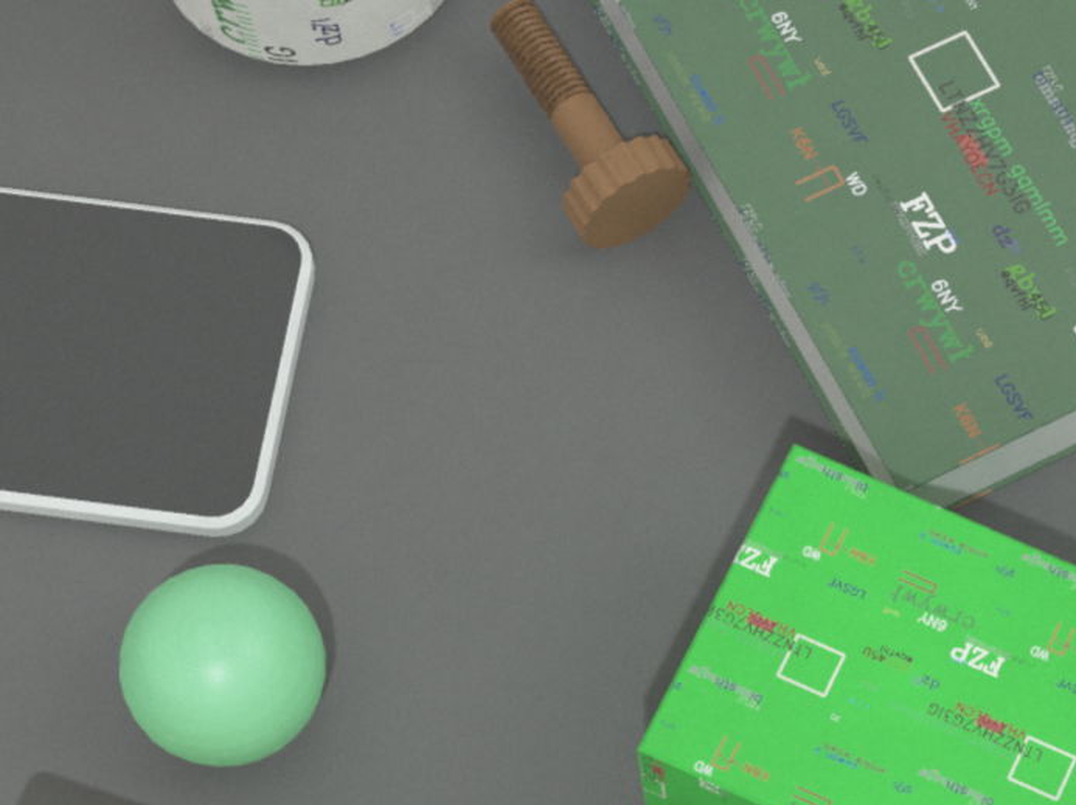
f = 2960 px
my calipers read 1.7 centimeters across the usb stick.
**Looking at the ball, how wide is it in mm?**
42 mm.

